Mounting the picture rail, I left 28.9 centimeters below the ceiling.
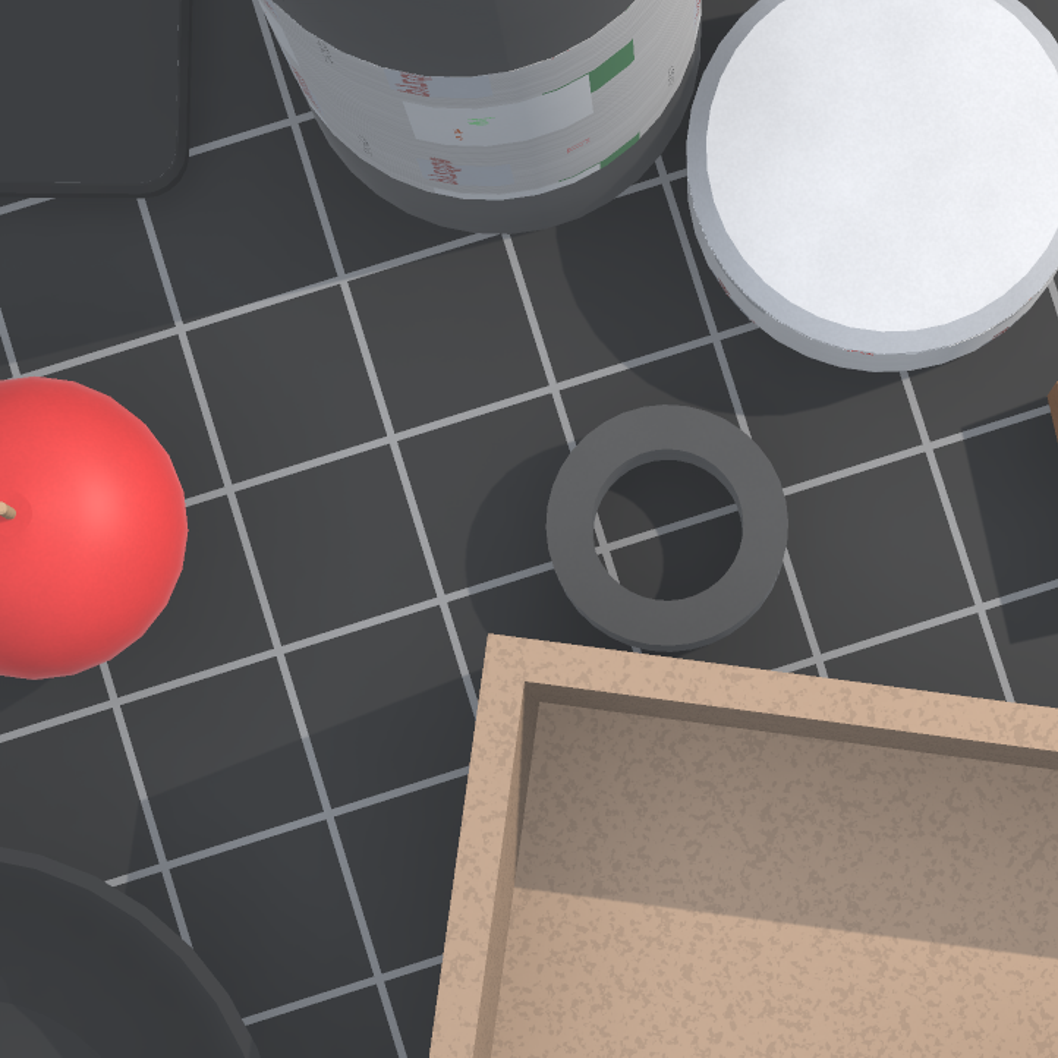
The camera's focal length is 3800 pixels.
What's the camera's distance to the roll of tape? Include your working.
Actual span ≈ 5.1 cm
Opposite edges: (560, 581), (776, 473)
Span in the image = sqrt((776 - 560)^2 + (581 - 473)^2) = 241 px
Depth = focal length * actual span / span in the image = 3800 * 5.1 / 241 = 80.4 cm
